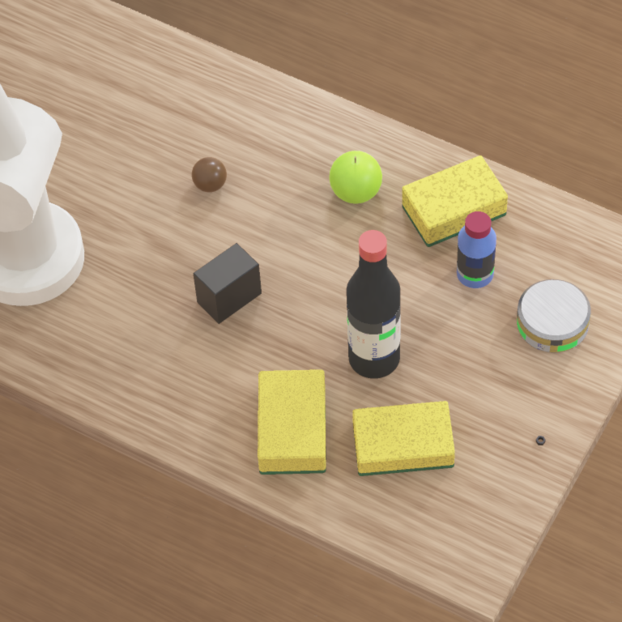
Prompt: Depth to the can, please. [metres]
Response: 2.41 meters

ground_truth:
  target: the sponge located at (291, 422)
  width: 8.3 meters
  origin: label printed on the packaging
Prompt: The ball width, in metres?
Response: 0.04 meters

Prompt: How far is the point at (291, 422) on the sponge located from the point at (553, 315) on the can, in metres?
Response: 0.33 meters

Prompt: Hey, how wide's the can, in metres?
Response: 0.08 meters

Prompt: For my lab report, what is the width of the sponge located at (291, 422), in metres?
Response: That 8.3 meters doesn't fit this picture. I'd estimate 0.07 meters.

